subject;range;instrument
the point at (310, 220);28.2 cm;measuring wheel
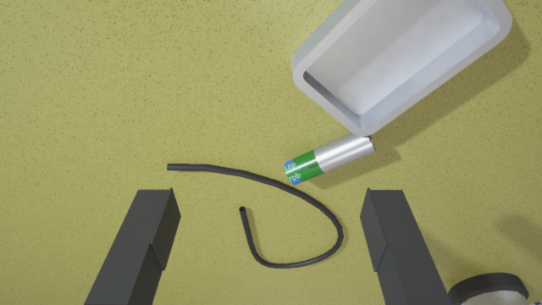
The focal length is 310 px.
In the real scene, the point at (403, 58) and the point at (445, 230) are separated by 19.6 cm, point to point.
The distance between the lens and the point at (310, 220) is 28.2 cm.
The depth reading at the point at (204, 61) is 18.1 cm.
